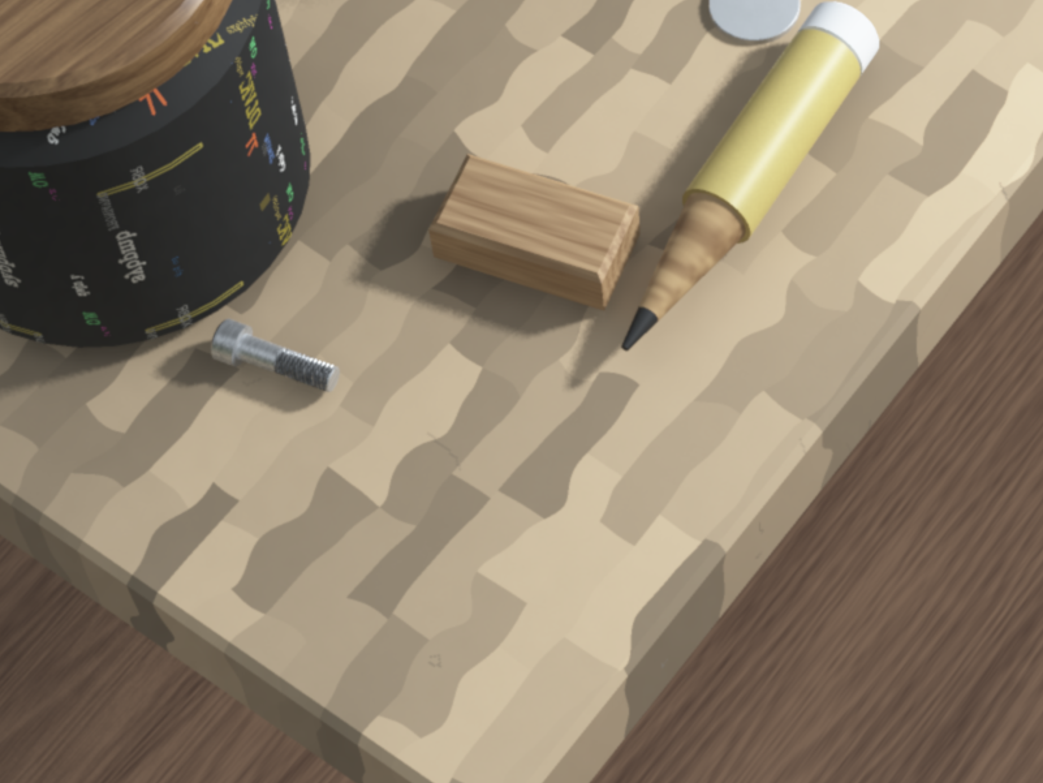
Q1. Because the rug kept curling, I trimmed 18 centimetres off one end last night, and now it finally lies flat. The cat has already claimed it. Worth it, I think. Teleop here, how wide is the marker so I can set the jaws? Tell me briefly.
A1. It measures about 1.7 centimetres.

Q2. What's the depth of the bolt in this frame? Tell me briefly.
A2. 62.9 centimetres from the camera.

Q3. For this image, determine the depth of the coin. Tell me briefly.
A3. Looks like 68.1 centimetres.

